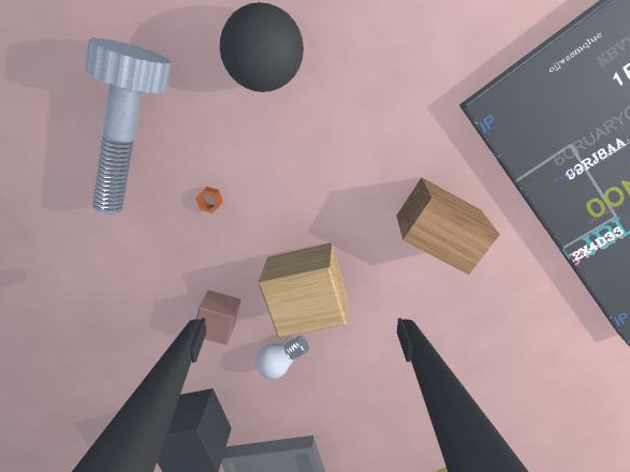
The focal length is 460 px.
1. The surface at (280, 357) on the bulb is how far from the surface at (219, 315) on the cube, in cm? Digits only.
4.8
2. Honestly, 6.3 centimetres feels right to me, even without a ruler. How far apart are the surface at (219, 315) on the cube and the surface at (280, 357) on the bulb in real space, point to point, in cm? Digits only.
4.8
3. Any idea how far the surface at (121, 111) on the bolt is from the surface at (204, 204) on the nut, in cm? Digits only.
6.8
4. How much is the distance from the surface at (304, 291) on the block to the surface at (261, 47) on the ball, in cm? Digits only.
12.6
